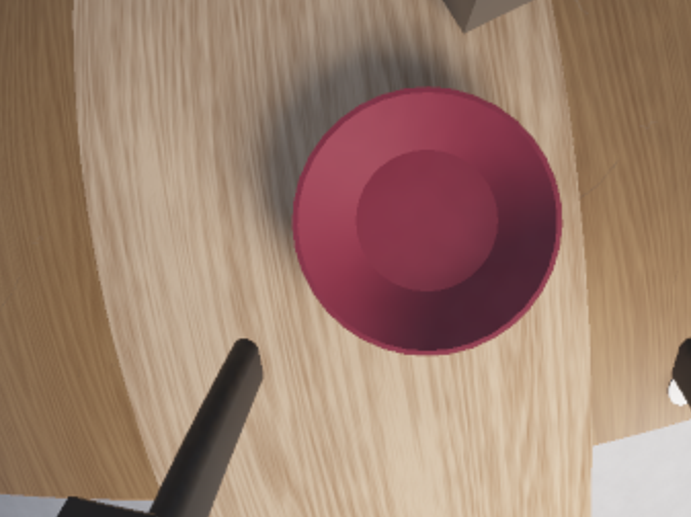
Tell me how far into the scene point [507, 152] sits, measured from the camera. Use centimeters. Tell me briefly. Maybe 26 centimetres.
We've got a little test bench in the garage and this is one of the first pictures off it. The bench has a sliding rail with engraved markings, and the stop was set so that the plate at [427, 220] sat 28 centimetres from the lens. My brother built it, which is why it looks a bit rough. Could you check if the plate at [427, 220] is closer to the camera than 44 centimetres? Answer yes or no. Yes
